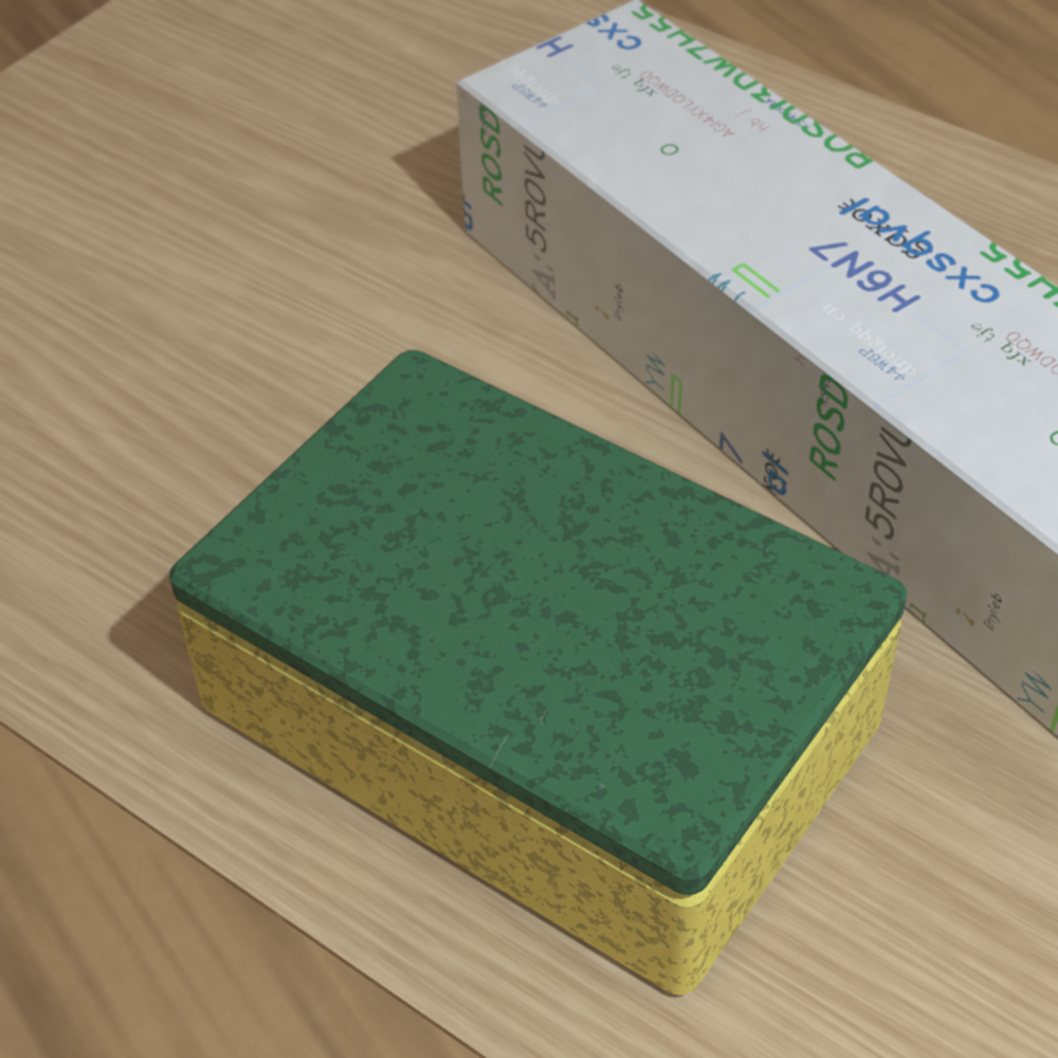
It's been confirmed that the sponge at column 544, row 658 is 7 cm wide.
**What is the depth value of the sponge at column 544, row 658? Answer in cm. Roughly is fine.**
27

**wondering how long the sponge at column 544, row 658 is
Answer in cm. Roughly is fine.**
10

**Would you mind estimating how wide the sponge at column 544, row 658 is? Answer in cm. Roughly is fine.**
7

